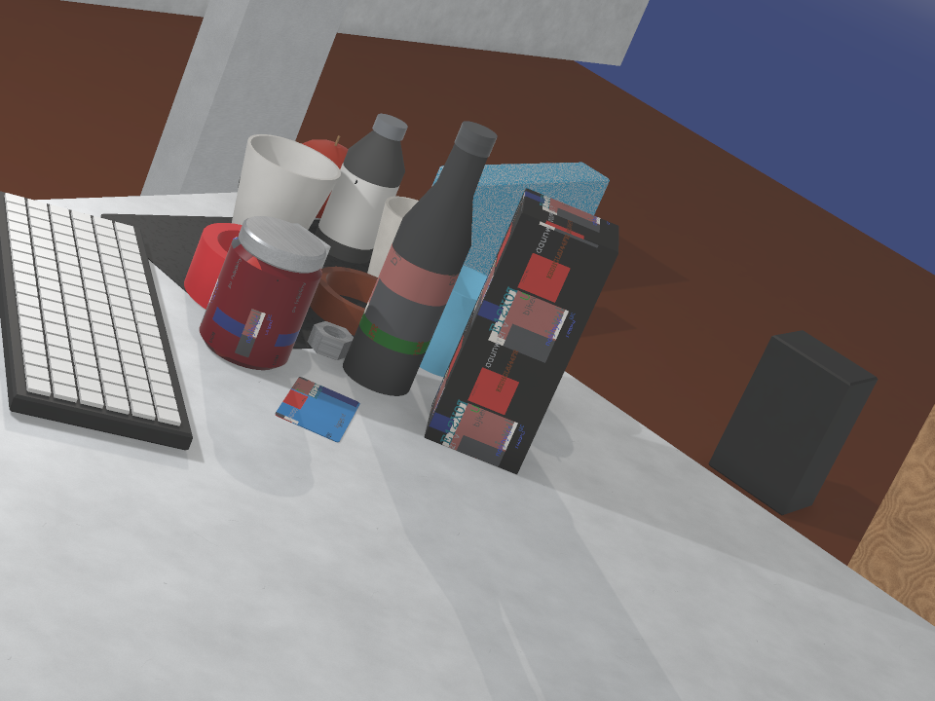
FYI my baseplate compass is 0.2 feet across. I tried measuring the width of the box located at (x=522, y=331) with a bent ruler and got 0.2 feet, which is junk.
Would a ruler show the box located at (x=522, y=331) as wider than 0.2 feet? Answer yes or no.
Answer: yes
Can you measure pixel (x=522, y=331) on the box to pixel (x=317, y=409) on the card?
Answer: roughly 0.6 feet
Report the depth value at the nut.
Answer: roughly 5.5 feet
